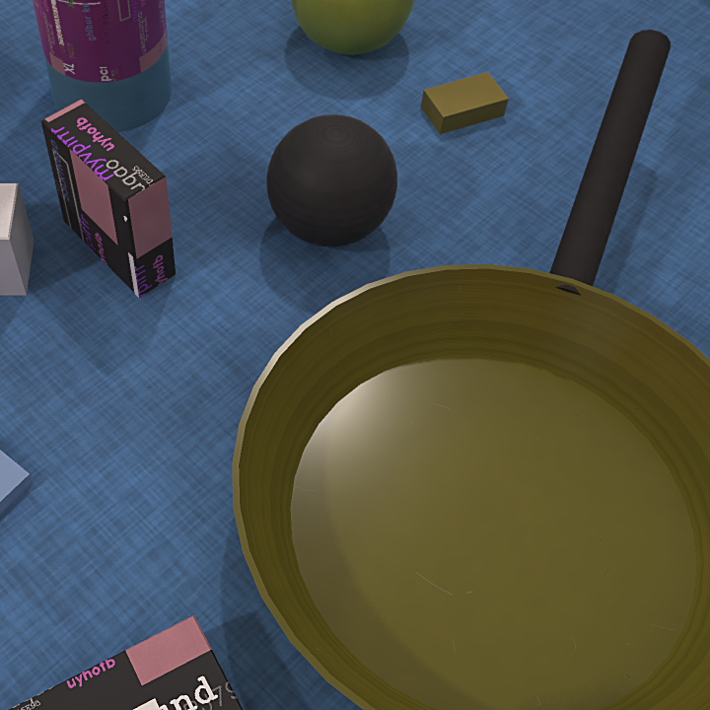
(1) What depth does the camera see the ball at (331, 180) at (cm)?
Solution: 51.3
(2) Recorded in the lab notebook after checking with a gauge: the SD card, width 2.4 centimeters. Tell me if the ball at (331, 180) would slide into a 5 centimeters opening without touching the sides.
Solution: Nope
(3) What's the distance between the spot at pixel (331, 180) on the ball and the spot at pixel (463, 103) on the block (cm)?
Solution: 14.9
